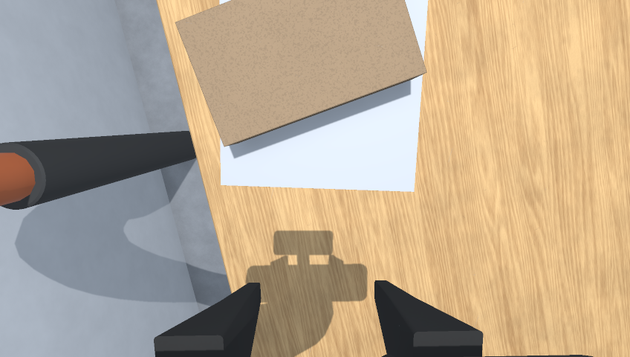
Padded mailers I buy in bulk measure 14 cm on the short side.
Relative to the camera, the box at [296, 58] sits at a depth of 40.7 cm.
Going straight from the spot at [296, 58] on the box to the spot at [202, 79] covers 10.6 cm.
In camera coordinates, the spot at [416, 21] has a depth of 47.1 cm.
